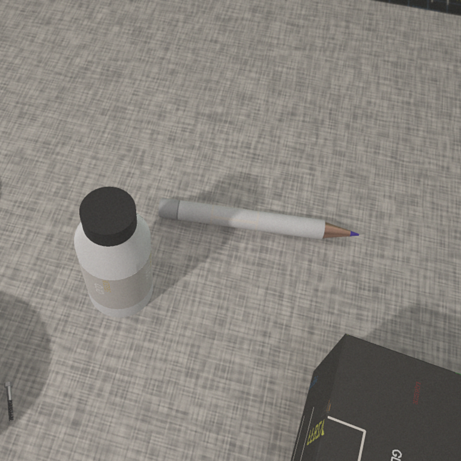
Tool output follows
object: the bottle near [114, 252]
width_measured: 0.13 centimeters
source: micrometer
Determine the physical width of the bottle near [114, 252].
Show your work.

0.13 centimeters can't be right, so I'll go by the picture.
Depth ≈ 31.0 cm
Edge pixels: (77, 254), (150, 250)
Span in pixels = √((150 − 77)² + (254 − 250)²) = 73 px
Focal length ≈ 550 px
True span = depth × span in pixels / focal length = 31.0 × 73 / 550 = 4.1 cm
